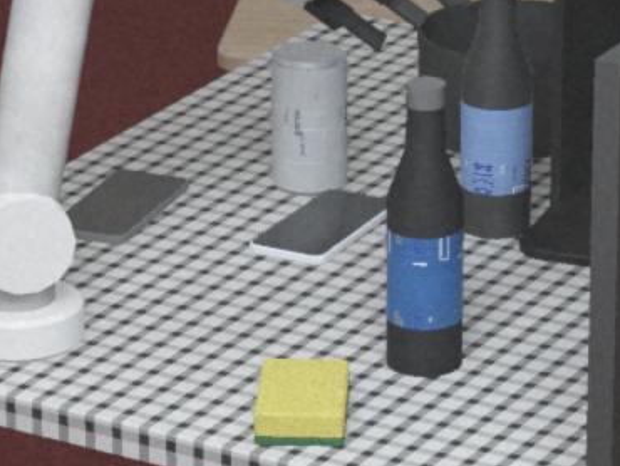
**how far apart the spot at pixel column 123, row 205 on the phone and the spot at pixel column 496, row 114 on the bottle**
They're about 1.1 feet apart.

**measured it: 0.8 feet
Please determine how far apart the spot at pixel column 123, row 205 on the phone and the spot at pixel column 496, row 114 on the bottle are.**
It's 0.8 feet.

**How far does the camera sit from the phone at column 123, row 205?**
7.9 feet from the camera.

